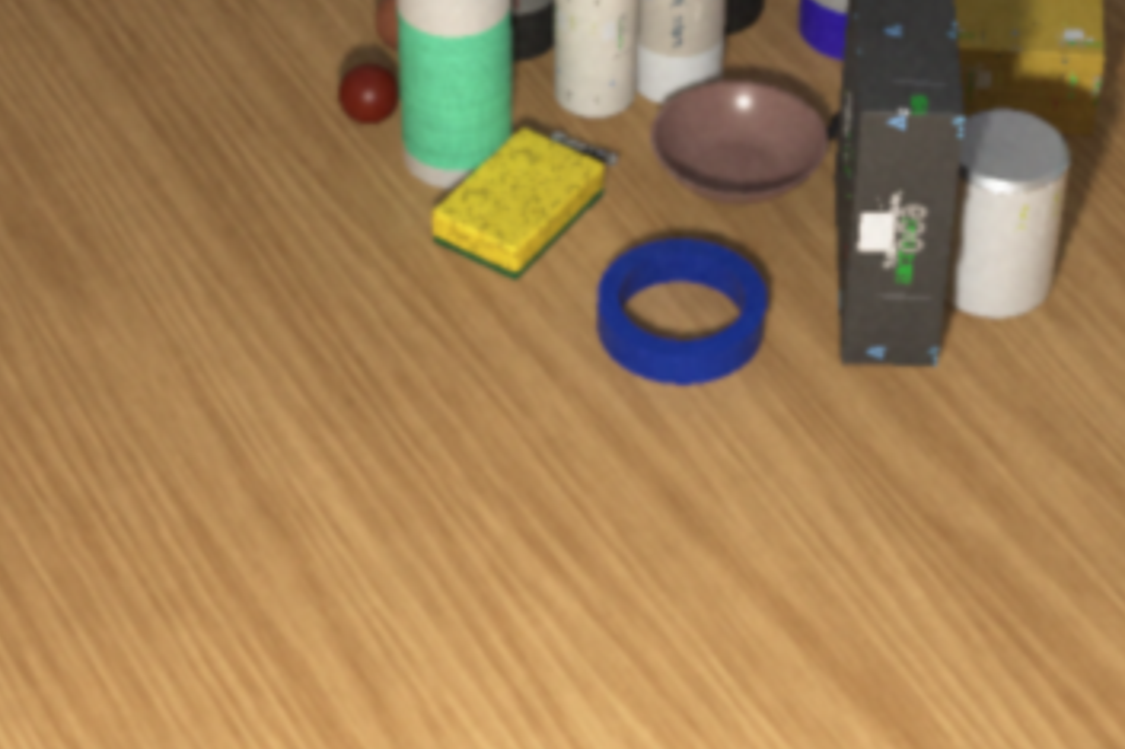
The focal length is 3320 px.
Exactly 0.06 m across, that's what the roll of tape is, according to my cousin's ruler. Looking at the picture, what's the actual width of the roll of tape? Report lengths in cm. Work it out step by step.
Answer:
True size = 6.0 cm (your figure)
So the width is 6.0 cm.
